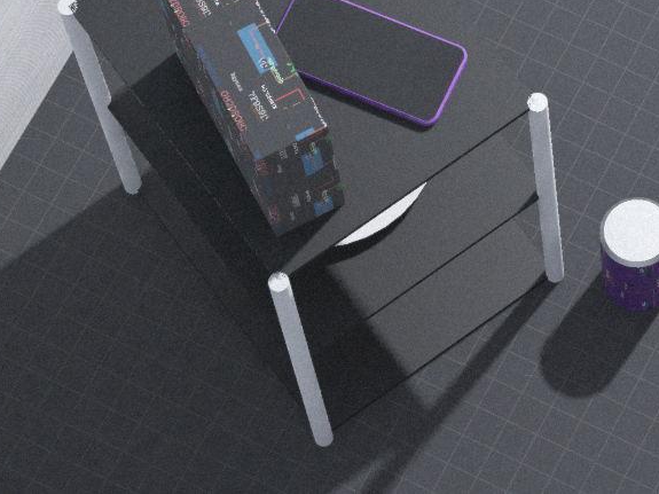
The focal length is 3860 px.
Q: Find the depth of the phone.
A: The phone has a depth from the camera of 3.14 metres.
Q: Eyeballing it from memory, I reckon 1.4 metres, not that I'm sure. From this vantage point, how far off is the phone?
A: The distance between the lens and the phone is 3.14 metres.
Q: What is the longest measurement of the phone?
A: The longest visible dimension of the phone is 0.15 metres.
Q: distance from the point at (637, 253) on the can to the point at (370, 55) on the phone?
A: Taking depth into account, the point at (637, 253) on the can and the point at (370, 55) on the phone are 0.36 metres apart.
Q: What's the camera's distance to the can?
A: The distance between the lens and the can is 3.38 metres.
